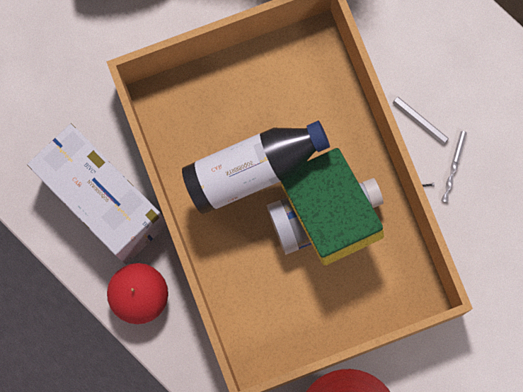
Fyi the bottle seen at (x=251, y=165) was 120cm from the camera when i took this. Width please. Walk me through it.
Distance ≈ 120.0 cm (your figure)
Edge pixels: (246, 139), (267, 186)
Apparent size = √((267 - 246)² + (186 - 139)²) = 51 px
Focal length ≈ 1160 px
Actual size = distance × apparent size / focal length = 120.0 × 51 / 1160 = 5.3 cm
